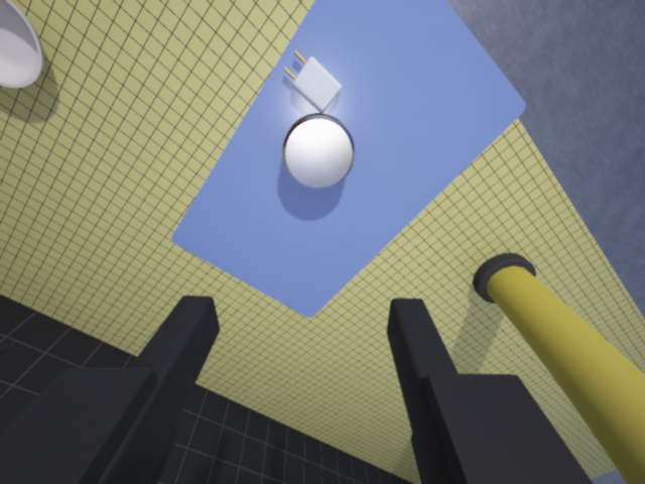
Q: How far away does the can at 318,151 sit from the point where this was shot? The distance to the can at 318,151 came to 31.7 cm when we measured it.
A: 31.7 cm
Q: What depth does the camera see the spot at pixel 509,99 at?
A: roughly 32.9 cm
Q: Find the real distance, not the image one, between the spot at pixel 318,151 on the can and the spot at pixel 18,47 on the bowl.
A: roughly 32.8 cm
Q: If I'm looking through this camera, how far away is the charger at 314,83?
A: roughly 30.2 cm
